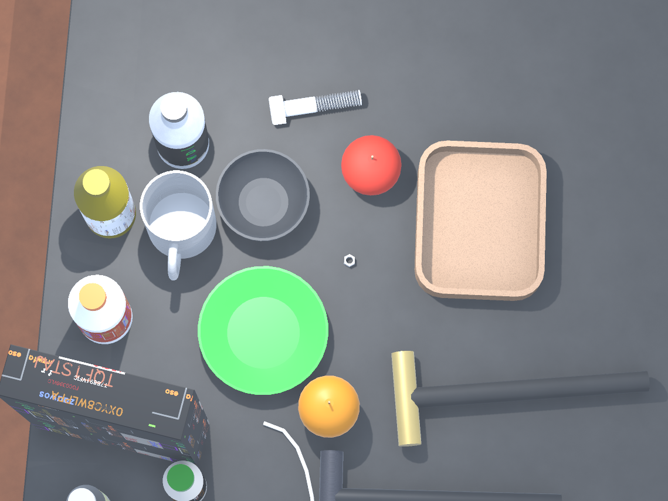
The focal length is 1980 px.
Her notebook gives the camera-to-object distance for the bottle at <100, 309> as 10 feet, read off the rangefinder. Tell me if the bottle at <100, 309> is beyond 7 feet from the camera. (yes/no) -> Yes.
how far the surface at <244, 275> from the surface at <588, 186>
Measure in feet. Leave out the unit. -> 2
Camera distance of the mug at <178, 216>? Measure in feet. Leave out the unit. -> 11
